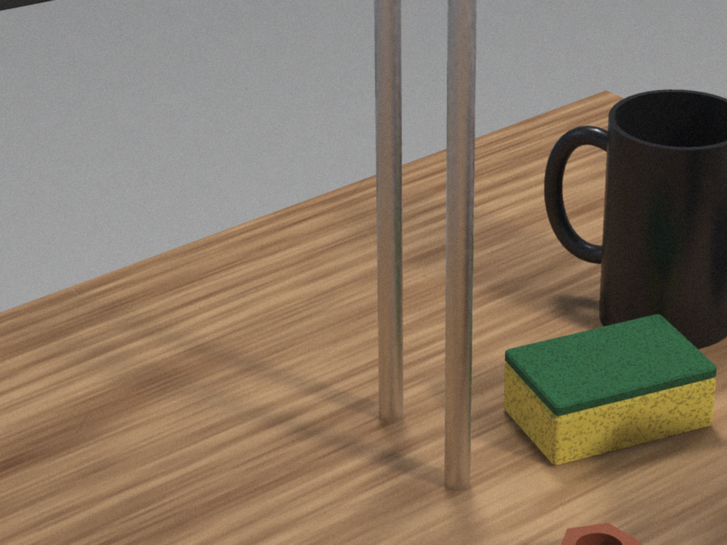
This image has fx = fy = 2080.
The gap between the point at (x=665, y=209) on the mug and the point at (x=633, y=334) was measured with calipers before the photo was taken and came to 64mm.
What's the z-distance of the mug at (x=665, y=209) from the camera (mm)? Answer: The depth is 1015mm.
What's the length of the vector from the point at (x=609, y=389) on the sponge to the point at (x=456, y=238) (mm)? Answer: I get 125mm.
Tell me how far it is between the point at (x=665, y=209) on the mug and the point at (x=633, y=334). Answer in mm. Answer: The answer is 64mm.
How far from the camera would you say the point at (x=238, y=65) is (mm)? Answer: 3573mm from the camera.
